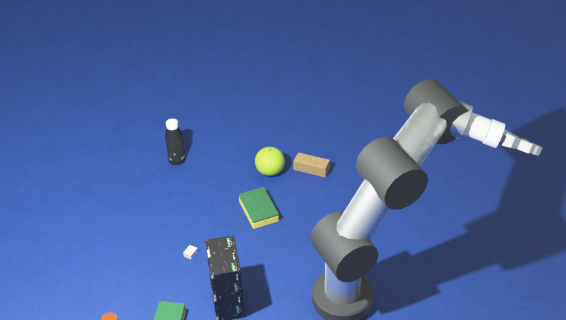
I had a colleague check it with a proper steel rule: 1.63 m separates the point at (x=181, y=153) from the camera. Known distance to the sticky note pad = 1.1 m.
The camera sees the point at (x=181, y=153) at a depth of 1.63 m.
